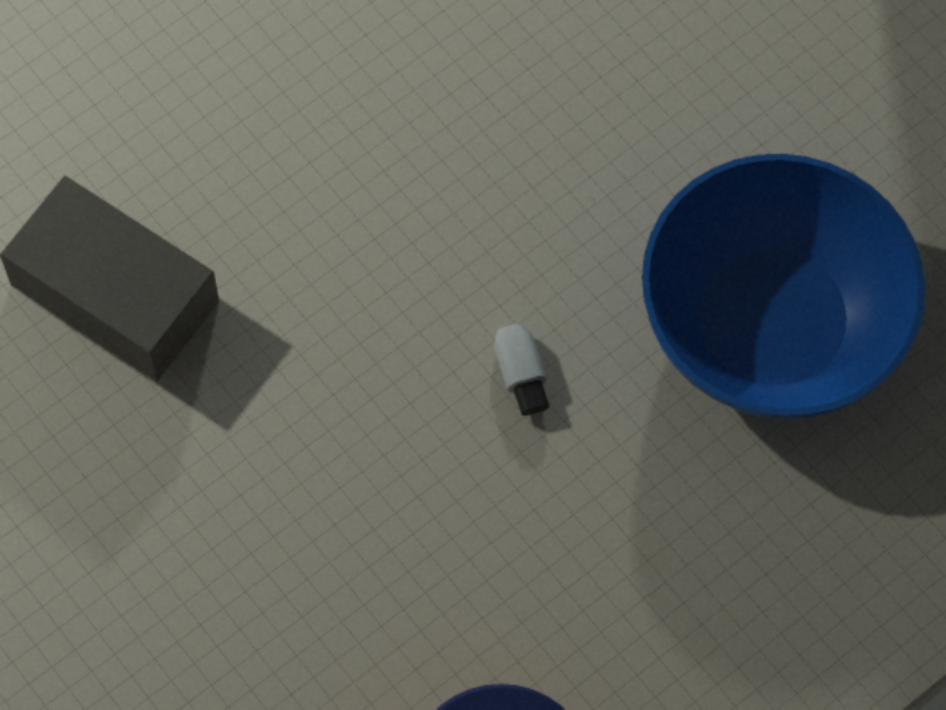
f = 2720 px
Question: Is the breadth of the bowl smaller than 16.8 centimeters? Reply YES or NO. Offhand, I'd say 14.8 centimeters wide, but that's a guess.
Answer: YES

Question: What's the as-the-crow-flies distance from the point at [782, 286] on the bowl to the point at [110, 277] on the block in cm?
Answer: 28.8 centimeters

